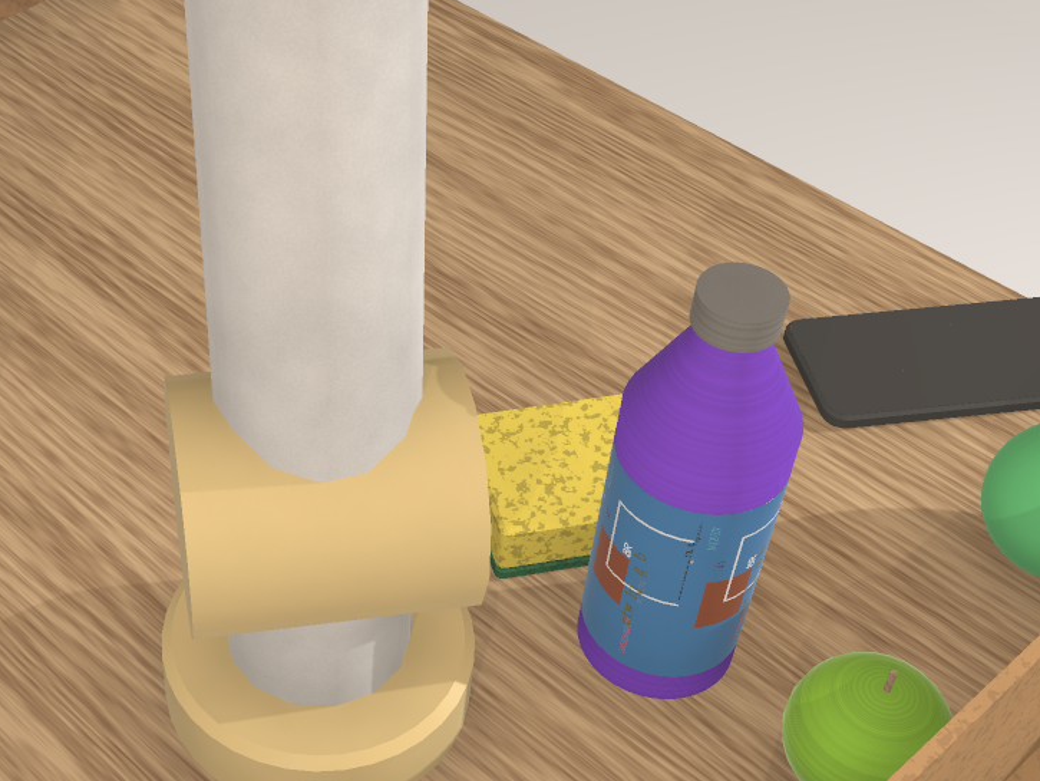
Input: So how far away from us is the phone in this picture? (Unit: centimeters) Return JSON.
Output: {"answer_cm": 76.2}
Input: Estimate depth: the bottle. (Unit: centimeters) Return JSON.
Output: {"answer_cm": 55.6}
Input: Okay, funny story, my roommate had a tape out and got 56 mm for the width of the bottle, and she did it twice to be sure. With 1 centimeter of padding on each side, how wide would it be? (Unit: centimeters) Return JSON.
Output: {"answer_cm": 7.6}
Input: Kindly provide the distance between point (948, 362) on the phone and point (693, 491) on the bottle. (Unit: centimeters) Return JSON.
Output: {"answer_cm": 25.5}
